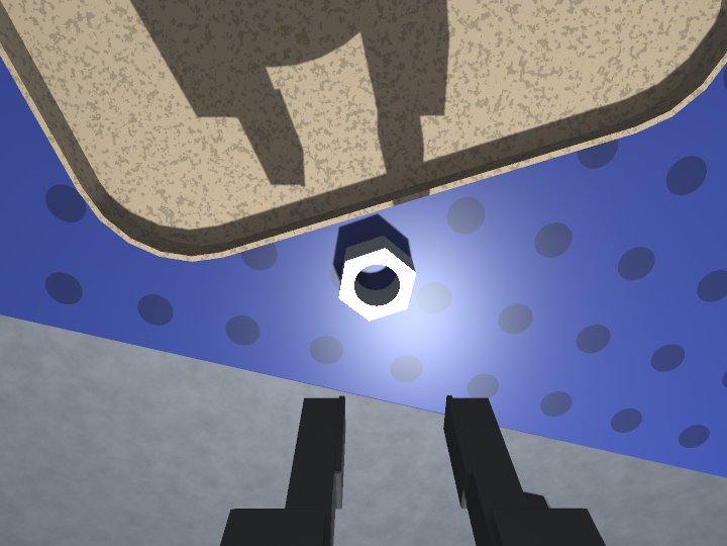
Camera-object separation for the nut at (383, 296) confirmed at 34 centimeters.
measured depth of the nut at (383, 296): 34 centimeters
